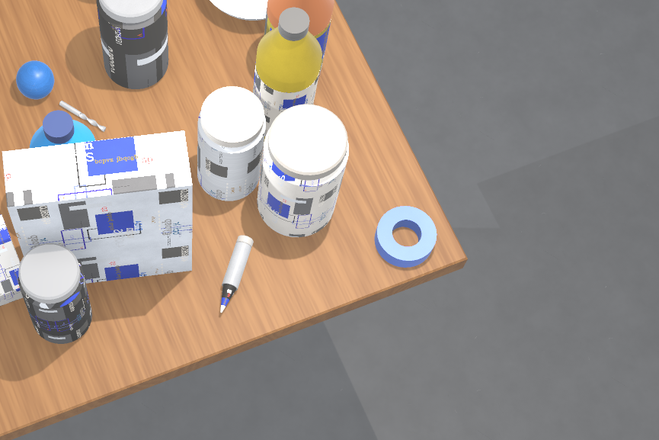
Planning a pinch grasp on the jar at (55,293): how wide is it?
Roughly 6.1 centimeters
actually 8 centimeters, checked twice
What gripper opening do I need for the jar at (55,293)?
8 centimeters
